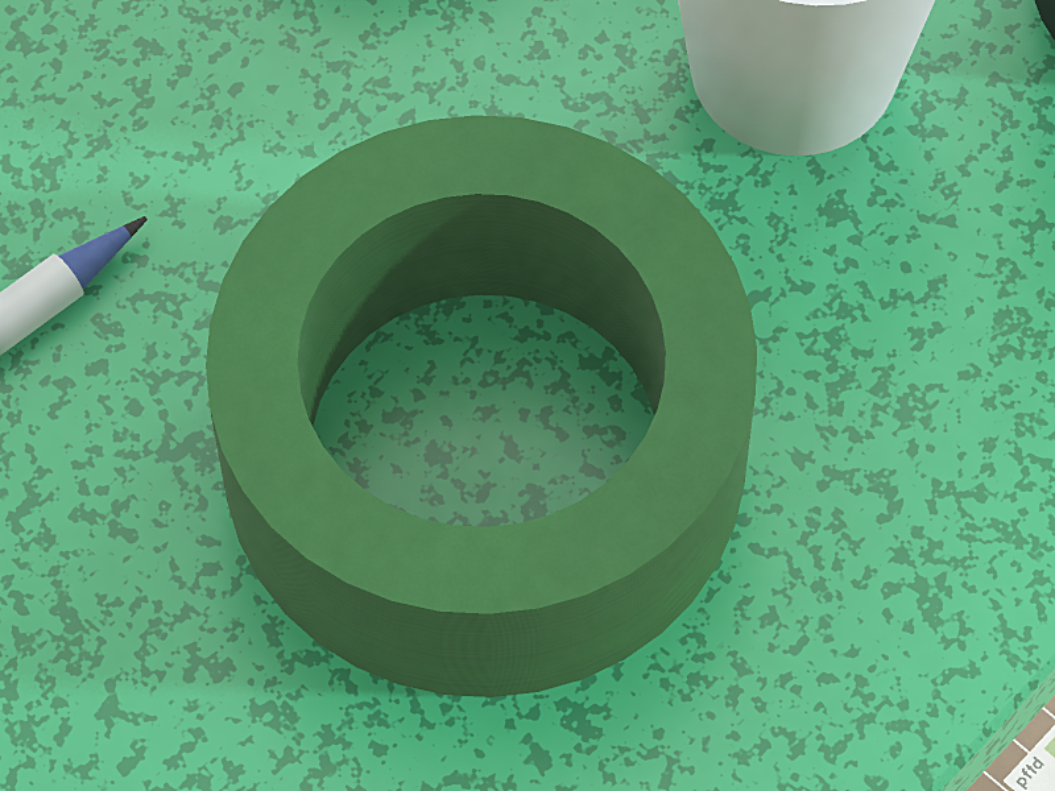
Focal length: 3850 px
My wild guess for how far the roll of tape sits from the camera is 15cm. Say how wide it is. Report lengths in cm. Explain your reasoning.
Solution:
Depth ~ 78.9 cm
Edge pixels: (208, 392), (752, 419)
Size in the image = sqrt((752 - 208)**2 + (419 - 392)**2) = 545 px
Real size = depth * size in the image / focal length = 78.9 * 545 / 3850 = 11.2 cm
